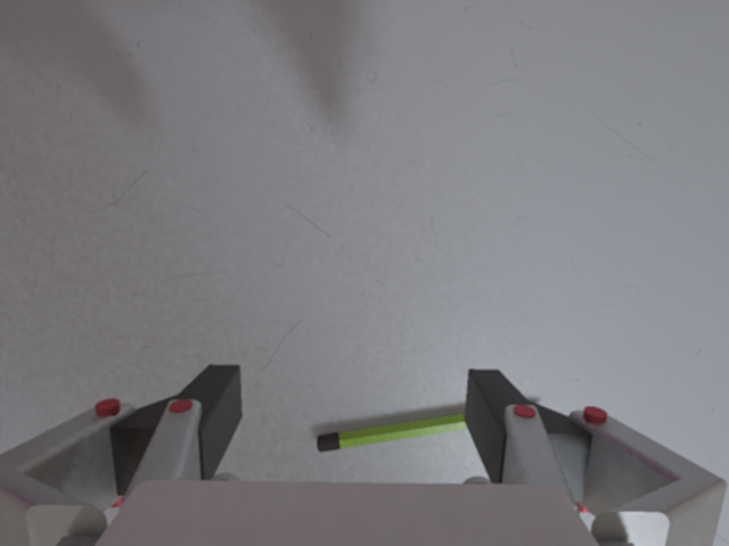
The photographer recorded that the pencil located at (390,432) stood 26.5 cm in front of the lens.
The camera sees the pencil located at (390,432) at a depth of 26.5 cm.
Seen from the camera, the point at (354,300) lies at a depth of 25.8 cm.
